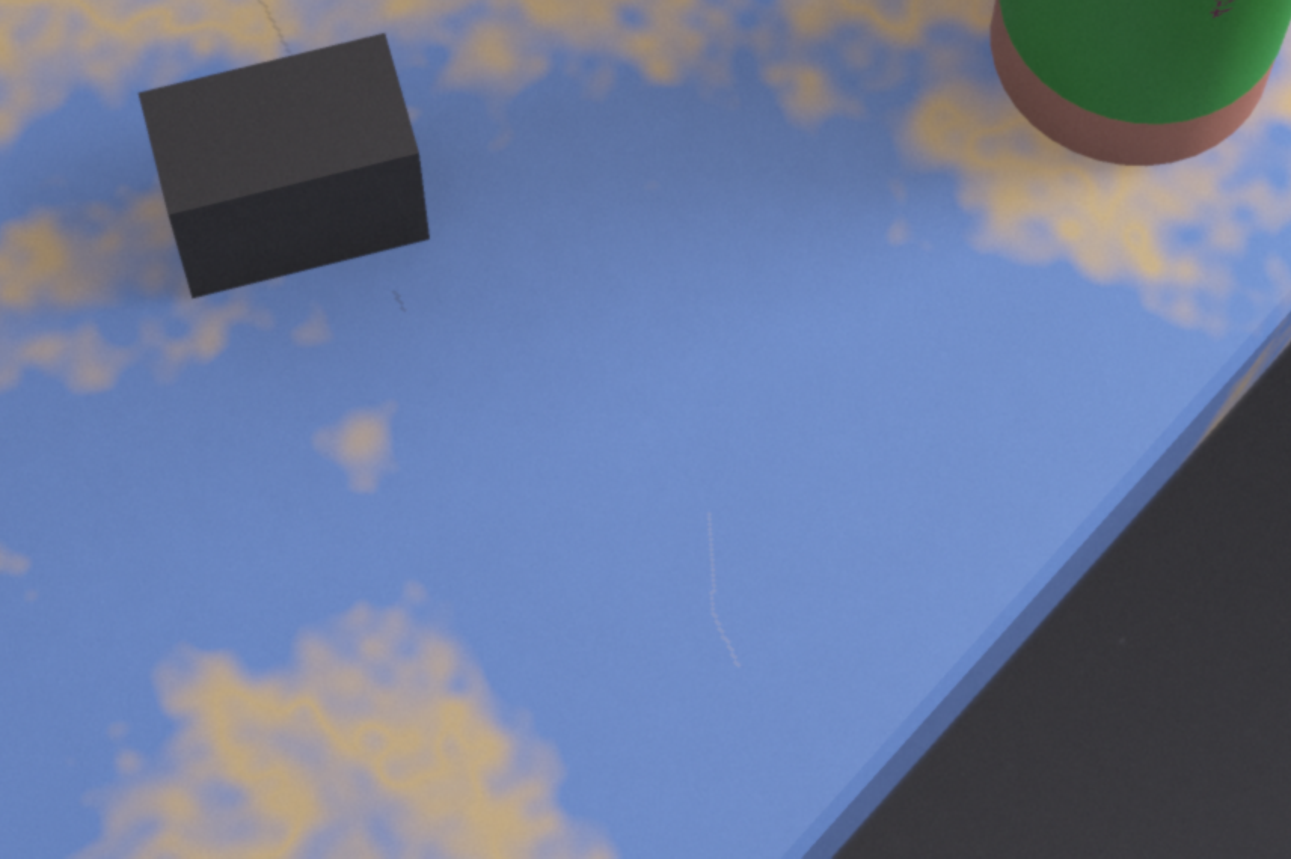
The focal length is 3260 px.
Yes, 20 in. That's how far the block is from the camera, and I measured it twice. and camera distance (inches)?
20 in

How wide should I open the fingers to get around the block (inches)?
around 1.6 in

